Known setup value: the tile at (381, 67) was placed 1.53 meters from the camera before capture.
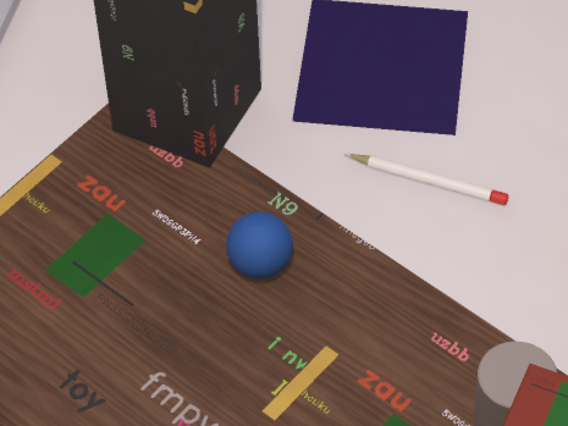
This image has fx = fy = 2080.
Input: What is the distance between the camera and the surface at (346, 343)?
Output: That's 1.39 meters.
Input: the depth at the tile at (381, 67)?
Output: It's 1.53 meters away.
